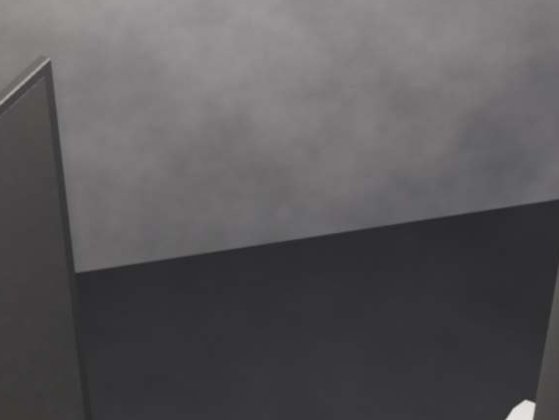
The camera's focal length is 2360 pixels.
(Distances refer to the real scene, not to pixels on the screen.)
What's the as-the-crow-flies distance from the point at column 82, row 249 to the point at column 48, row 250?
0.44 metres

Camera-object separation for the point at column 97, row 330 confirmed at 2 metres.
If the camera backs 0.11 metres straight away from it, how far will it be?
2.11 metres

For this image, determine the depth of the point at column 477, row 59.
2 metres

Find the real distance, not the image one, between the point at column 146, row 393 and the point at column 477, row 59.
0.4 metres

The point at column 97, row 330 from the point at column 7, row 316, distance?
0.42 metres

